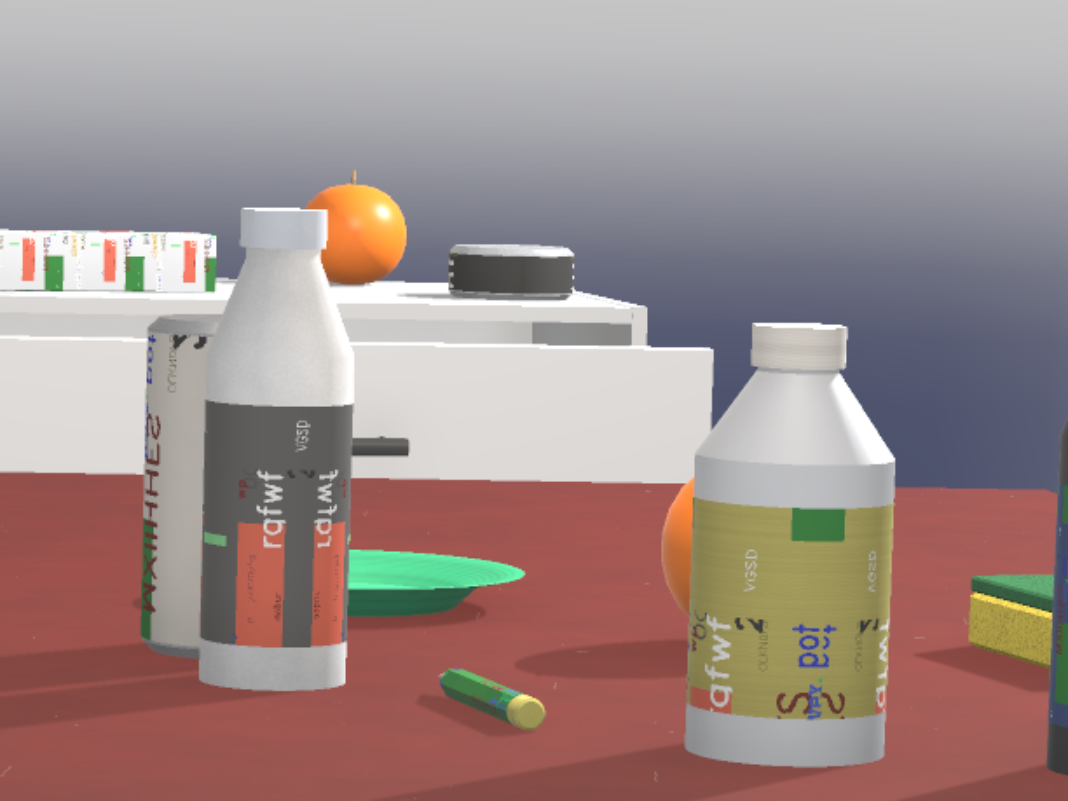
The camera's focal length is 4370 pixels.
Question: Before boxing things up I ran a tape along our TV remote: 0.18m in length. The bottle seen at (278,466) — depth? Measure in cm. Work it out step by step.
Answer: Real size ≈ 16.6 cm
Endpoints: (272, 690), (283, 208)
Size in the image = √((283 - 272)² + (690 - 208)²) = 482 px
Depth = focal length × real size / size in the image = 4370 × 16.6 / 482 = 150.5 cm
